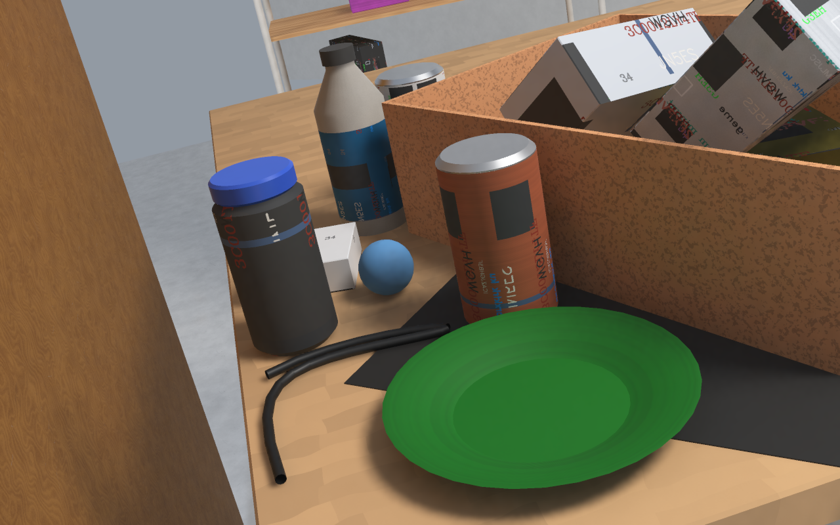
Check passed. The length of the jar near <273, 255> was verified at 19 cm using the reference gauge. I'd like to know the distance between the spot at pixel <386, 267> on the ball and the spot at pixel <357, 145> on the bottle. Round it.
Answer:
Straight line: 21 cm.
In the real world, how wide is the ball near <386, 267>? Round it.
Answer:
6 cm wide.
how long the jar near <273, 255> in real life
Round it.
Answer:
It's 19 cm.
